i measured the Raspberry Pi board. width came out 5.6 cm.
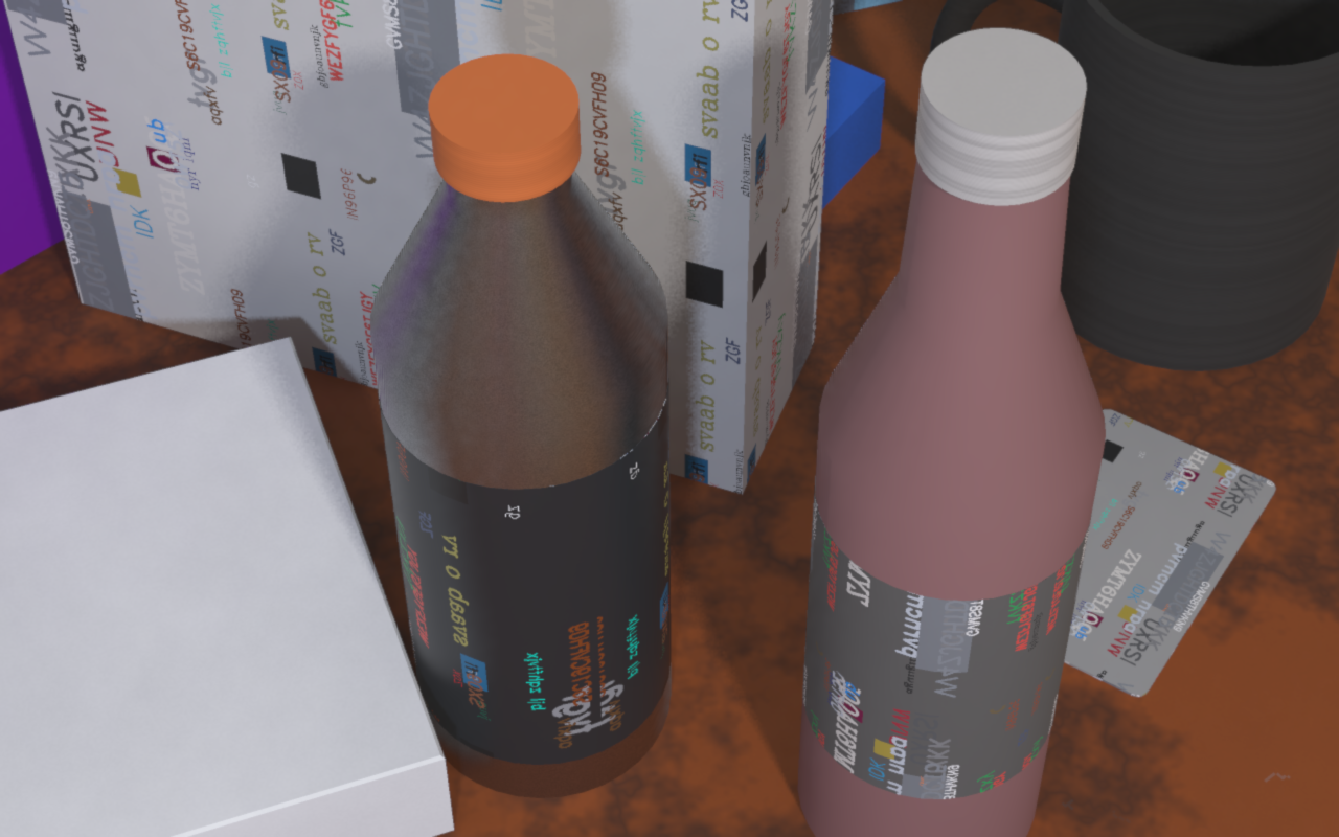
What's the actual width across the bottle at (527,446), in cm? It's about 6.3 cm across.
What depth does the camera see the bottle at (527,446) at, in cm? Roughly 52.8 cm.
